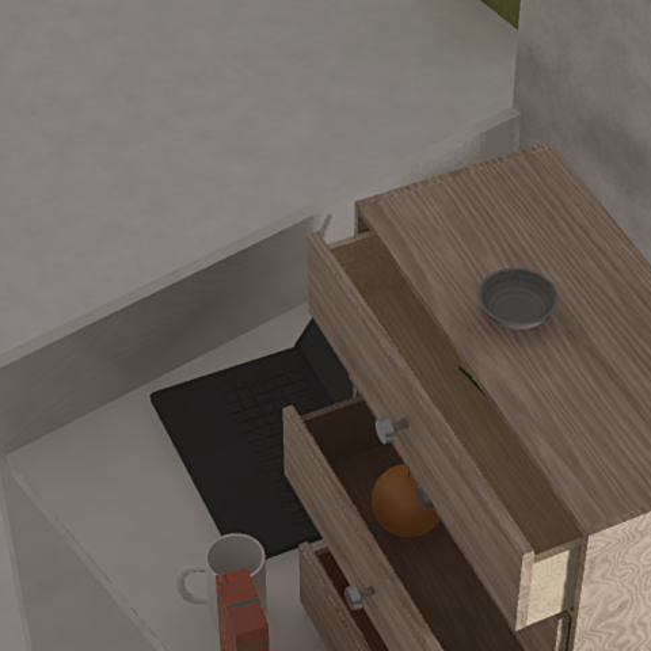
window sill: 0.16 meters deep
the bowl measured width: 0.08 meters.
